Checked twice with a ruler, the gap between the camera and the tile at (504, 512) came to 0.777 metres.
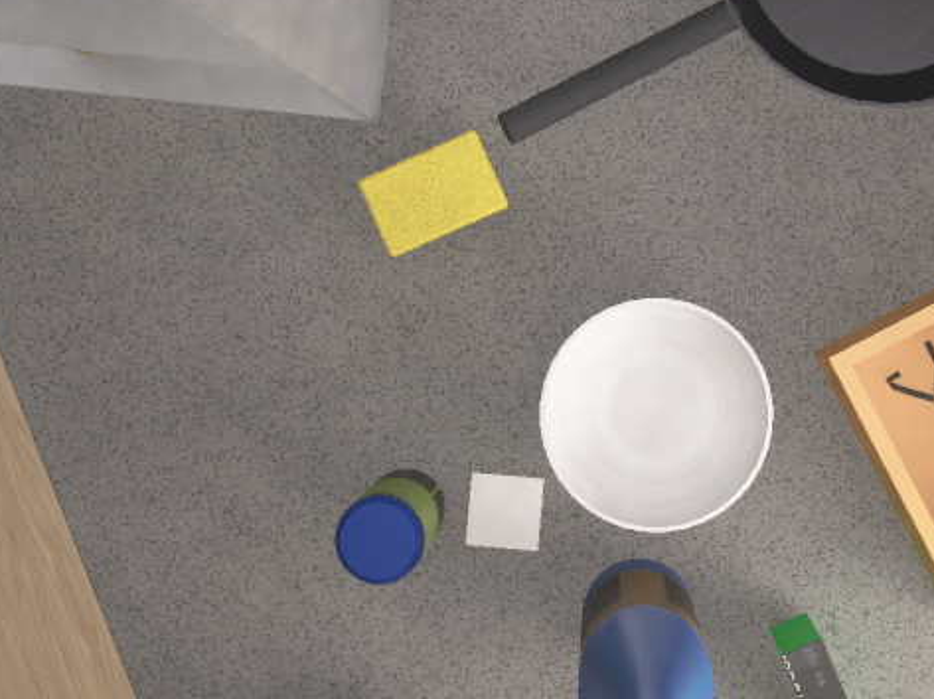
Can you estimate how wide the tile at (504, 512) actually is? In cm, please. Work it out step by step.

Distance = 77.7 cm, as given
Edges: (471, 508), (539, 514)
Span in pixels = sqrt((539 - 471)^2 + (514 - 508)^2) = 68 px
Focal length: about 1580 px
Actual span = distance * span in pixels / focal length = 77.7 * 68 / 1580 = 3.3 cm
